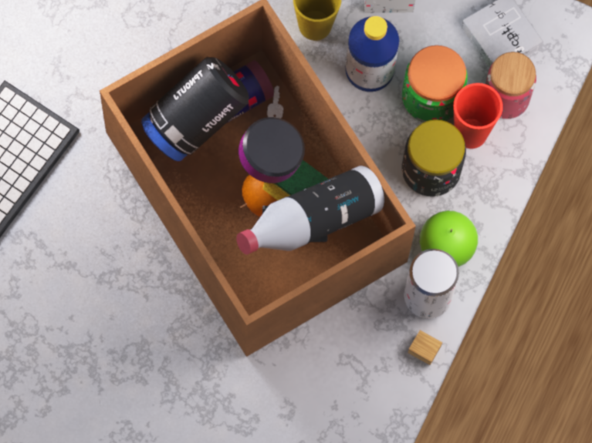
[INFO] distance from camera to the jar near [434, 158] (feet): 11.1
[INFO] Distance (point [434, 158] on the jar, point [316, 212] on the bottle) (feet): 0.7
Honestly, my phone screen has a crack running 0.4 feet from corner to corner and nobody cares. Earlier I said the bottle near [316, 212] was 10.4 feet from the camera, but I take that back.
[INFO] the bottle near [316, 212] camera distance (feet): 10.6
